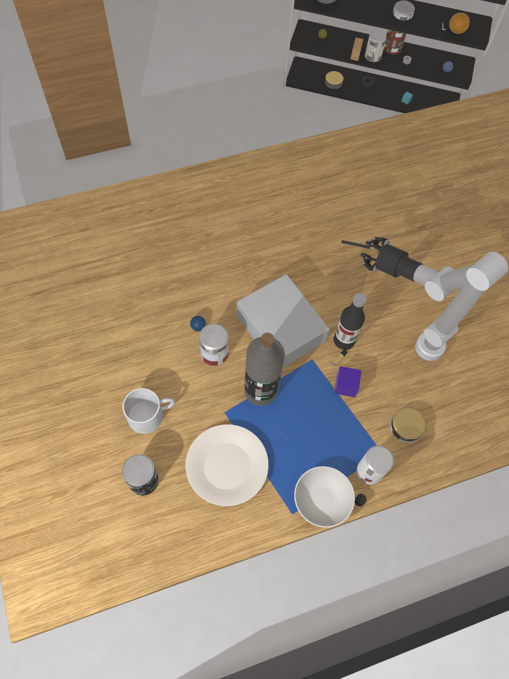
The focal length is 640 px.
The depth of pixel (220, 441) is 1.61 m.
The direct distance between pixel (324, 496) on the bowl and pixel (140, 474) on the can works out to 0.45 m.
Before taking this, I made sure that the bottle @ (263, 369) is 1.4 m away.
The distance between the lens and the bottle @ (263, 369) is 1.4 m.
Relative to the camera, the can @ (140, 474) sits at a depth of 1.41 m.
